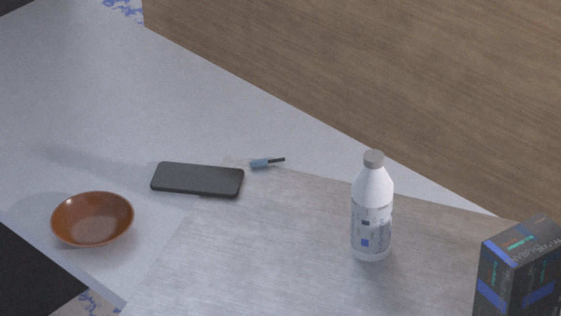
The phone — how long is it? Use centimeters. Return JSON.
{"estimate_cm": 14}

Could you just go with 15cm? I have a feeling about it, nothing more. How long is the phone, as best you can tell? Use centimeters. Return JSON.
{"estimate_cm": 14}

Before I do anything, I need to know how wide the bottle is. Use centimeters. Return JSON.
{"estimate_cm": 6}

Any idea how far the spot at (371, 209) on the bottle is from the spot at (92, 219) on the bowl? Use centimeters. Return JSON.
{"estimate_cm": 45}

